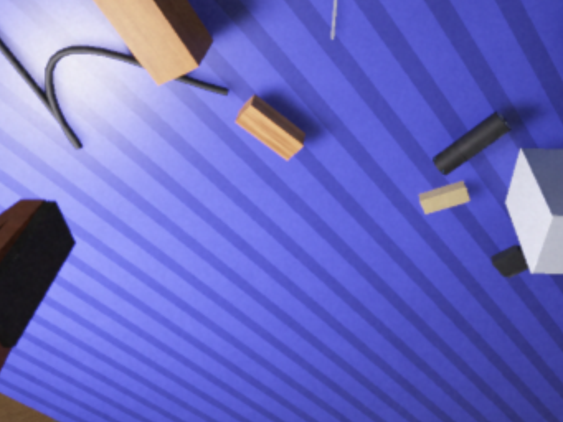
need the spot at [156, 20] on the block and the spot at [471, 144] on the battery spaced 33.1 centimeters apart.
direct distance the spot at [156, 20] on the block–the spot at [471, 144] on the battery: 26.8 centimeters
